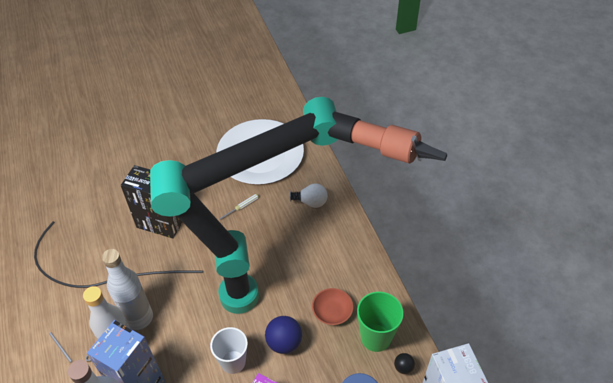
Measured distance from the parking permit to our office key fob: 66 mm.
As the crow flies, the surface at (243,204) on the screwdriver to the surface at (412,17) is 2093 mm.
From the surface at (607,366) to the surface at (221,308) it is 1504 mm.
